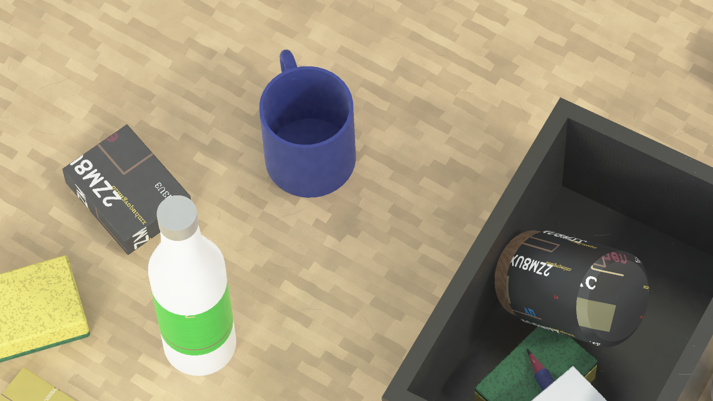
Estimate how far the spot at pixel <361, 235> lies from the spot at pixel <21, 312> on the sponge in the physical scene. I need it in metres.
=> roughly 0.3 metres
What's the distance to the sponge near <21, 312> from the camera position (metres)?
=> roughly 2.3 metres
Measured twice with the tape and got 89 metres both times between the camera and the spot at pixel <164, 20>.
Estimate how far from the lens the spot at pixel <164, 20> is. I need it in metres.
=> It looks closer to 2.4 metres, so I'd double-check that 89 metres.
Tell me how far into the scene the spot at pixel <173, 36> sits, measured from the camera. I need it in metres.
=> roughly 2.4 metres
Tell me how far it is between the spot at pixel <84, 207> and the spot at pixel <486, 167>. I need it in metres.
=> roughly 0.3 metres
